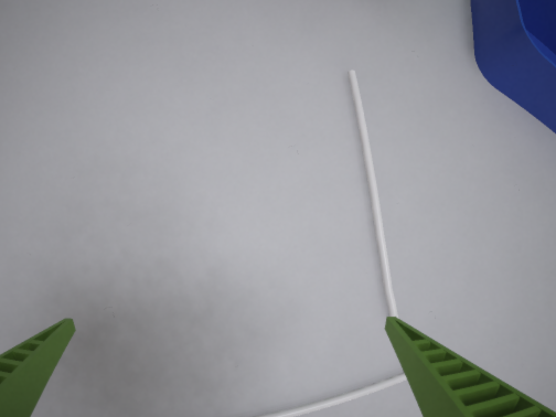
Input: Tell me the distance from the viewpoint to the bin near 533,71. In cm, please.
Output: 26.4
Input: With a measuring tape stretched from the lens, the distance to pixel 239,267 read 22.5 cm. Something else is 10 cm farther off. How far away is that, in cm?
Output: 32.5
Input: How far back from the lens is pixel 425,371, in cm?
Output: 7.5
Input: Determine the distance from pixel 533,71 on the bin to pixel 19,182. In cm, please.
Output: 45.5
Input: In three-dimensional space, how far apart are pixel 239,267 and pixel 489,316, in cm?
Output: 22.4
